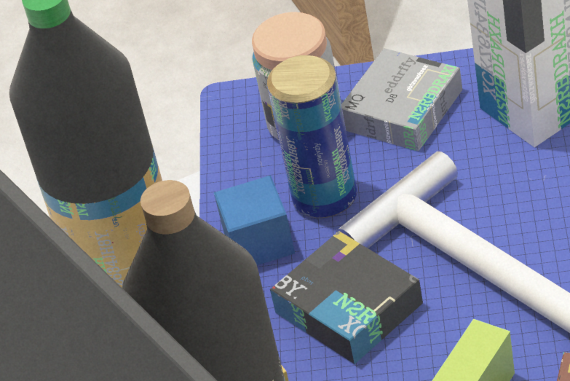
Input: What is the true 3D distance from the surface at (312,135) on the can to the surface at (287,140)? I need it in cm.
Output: 2.4cm.
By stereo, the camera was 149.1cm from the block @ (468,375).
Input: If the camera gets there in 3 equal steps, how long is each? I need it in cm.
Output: 49.7cm.
